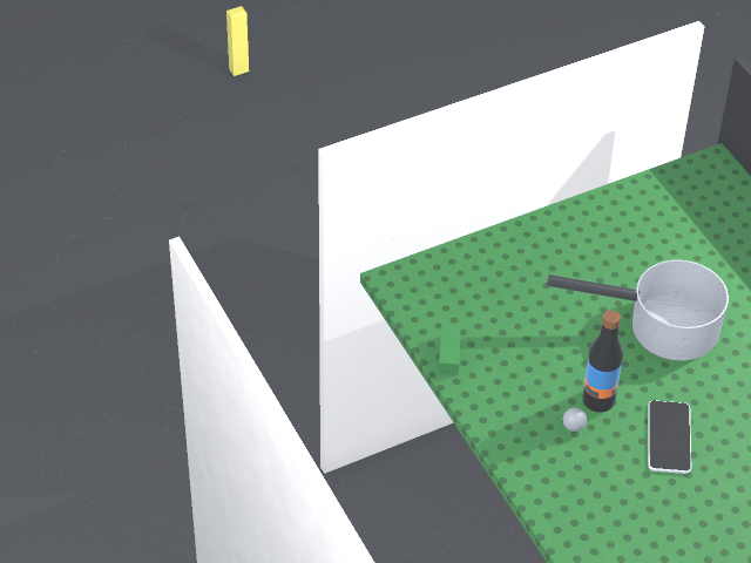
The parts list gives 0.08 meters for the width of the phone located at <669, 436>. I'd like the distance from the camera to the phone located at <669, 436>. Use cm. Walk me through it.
True span = 8.0 cm (given)
Opposite edges: (648, 436), (690, 436)
Apparent span = 690 − 648 = 42 px
Focal length ≈ 2000 px
Depth = focal length × true span / apparent span = 2000 × 8.0 / 42 = 381.0 cm
